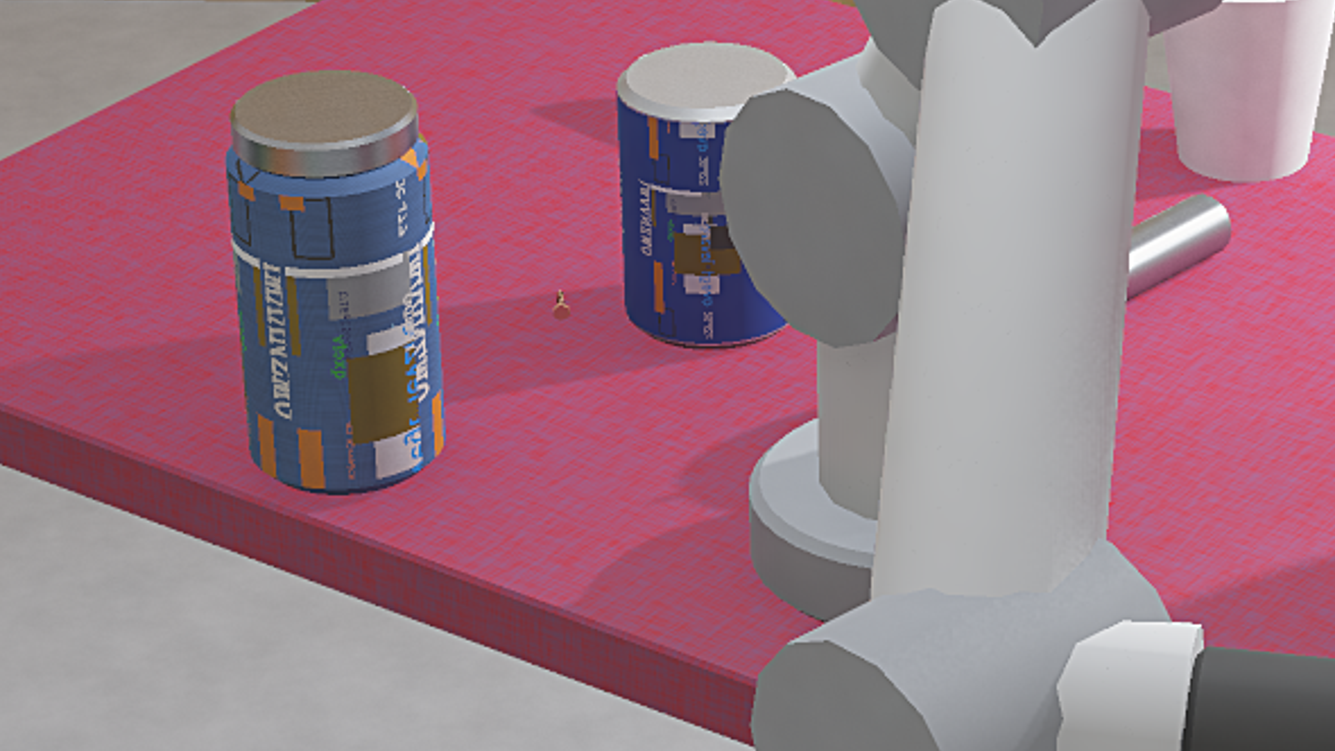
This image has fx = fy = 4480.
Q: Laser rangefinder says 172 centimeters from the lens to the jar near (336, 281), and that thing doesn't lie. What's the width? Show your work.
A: Depth = 172.0 cm (from the question)
Edge pixels: (236, 290), (434, 274)
Size in the image = √((434 − 236)² + (290 − 274)²) = 199 px
Actual size = depth × size in the image ÷ focal length = 172.0 × 199 ÷ 4480 = 7.6 cm
